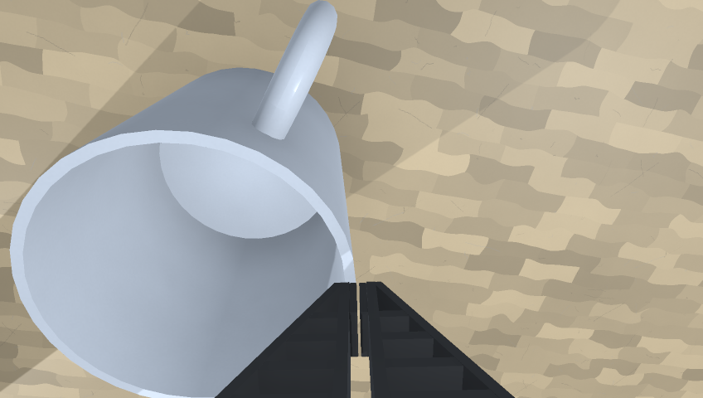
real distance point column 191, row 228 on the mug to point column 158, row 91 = 6.6 cm
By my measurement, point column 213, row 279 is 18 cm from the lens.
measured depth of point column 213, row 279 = 18 cm
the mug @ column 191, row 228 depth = 20 cm
